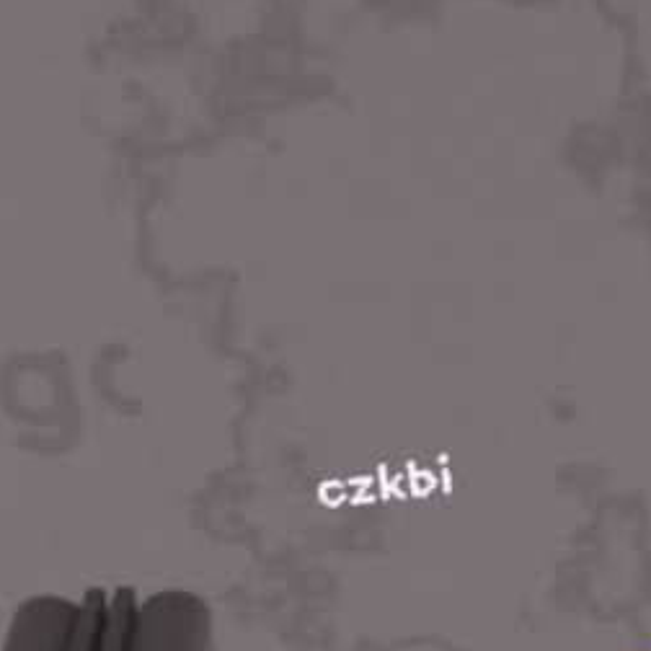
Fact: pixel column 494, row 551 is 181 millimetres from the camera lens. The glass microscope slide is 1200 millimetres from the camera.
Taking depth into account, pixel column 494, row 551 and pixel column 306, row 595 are 29 millimetres apart.
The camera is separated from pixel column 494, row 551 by 181 millimetres.
